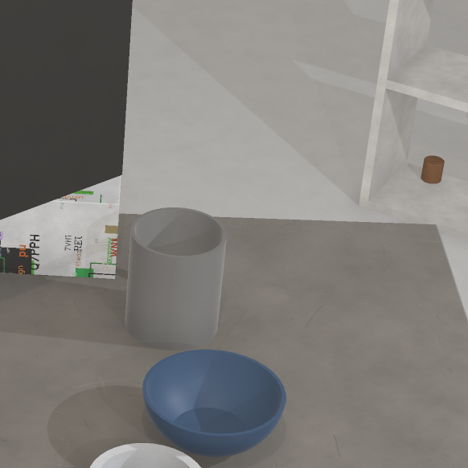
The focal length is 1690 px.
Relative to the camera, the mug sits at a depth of 4.7ft.
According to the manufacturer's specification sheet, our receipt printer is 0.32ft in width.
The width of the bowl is 0.4ft.
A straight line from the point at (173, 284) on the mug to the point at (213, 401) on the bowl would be 0.4ft long.
